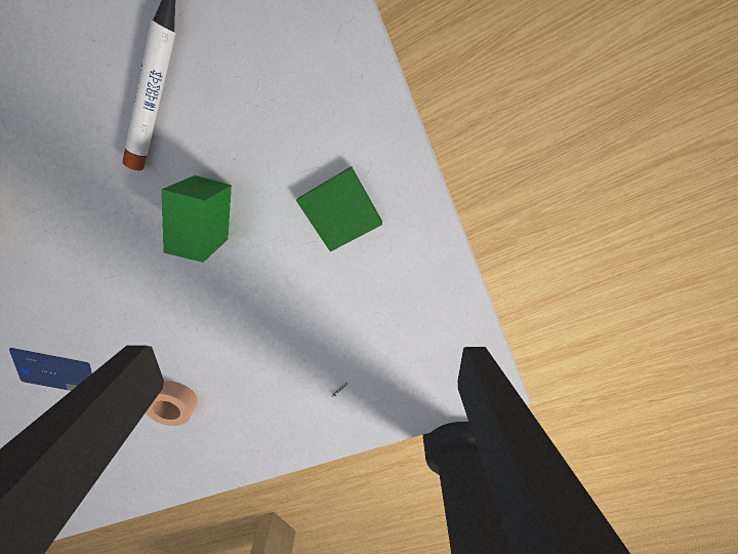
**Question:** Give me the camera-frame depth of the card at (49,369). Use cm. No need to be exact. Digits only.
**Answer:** 38

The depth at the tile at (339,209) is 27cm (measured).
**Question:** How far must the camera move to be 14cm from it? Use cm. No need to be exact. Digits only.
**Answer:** 13

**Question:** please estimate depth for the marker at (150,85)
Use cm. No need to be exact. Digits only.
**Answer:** 23

